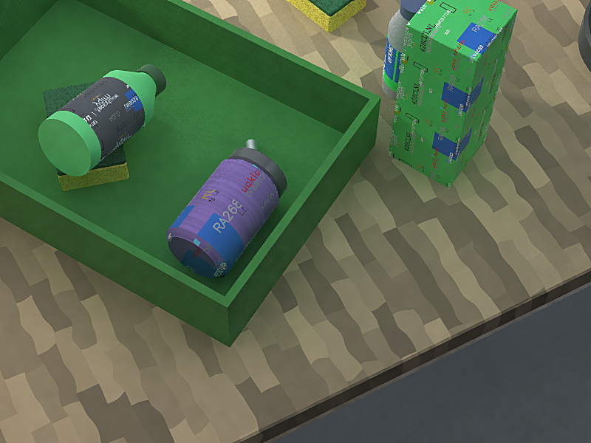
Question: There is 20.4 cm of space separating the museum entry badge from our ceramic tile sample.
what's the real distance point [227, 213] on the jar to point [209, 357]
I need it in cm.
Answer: 12.8

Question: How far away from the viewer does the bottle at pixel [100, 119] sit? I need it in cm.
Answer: 109.9

